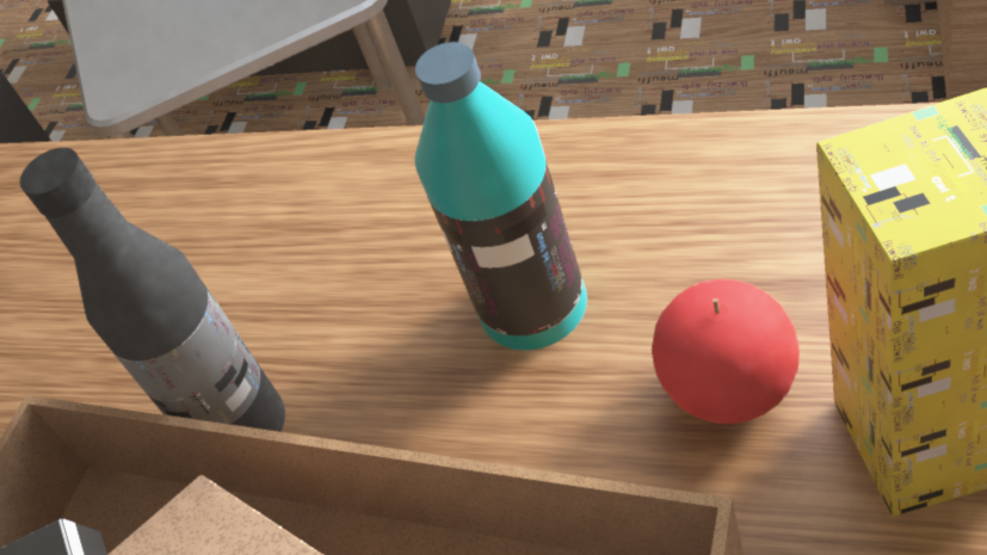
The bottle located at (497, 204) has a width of 64mm.
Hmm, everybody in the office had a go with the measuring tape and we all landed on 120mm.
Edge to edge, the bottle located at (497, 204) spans 120mm.
